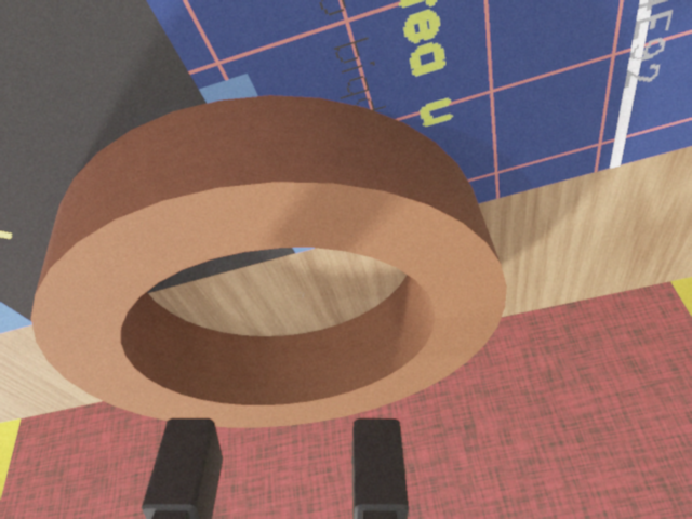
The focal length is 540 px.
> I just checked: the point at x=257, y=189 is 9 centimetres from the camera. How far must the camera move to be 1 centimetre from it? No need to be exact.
8 centimetres
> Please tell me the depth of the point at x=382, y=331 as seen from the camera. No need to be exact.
16 centimetres
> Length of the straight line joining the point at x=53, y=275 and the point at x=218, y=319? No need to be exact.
7 centimetres
